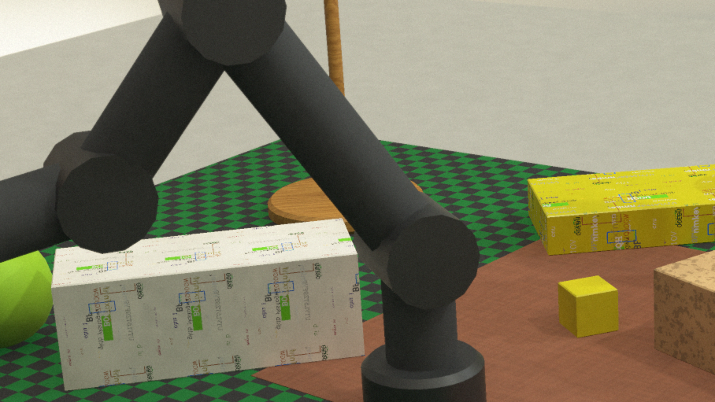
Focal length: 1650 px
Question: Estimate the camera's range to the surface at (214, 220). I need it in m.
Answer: 1.299 m

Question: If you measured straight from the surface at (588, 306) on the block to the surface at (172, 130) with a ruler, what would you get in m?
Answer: 0.309 m

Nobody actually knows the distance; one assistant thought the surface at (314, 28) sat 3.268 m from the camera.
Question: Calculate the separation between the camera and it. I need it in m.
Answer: 6.223 m

